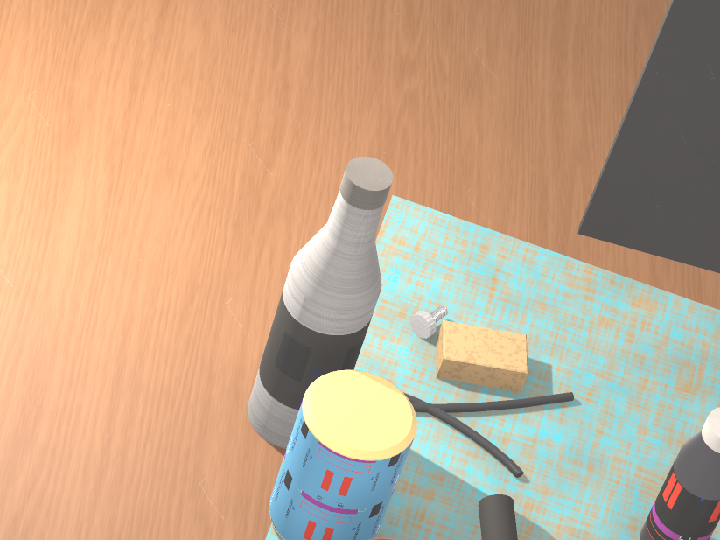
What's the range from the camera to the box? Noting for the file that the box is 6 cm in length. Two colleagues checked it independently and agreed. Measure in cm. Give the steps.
Real size = 6.0 cm (given)
Endpoints: (436, 348), (527, 364)
Size in the image = sqrt((527 - 436)^2 + (364 - 348)^2) = 92 px
Focal length: about 2690 px
Distance from the camera = focal length * real size / size in the image = 2690 * 6.0 / 92 = 175.4 cm
